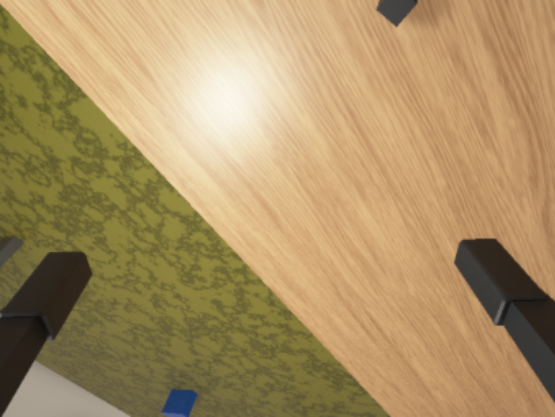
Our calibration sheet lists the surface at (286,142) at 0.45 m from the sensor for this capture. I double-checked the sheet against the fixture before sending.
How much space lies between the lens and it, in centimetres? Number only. 45
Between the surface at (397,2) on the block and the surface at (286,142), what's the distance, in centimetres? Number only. 18.4
